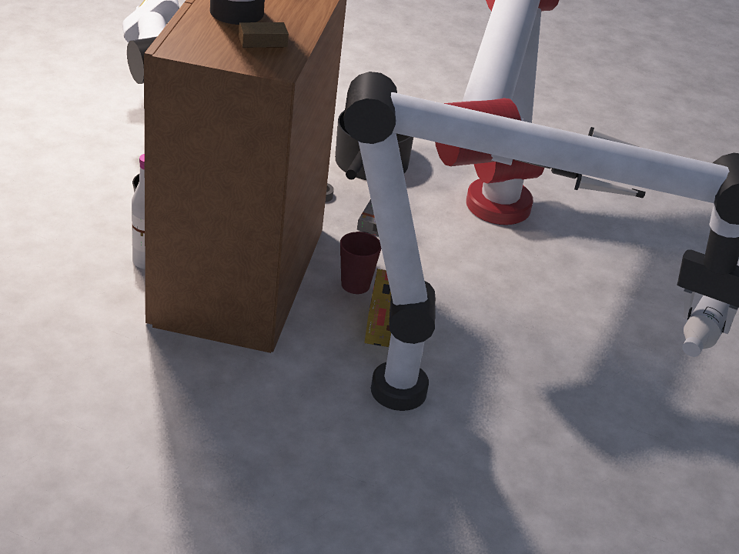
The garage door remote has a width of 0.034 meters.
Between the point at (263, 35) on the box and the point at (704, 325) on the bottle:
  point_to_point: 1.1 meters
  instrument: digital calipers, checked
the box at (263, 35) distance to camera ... 2.44 meters
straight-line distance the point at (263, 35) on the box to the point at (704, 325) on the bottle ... 1.1 meters
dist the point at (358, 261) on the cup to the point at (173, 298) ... 0.46 meters
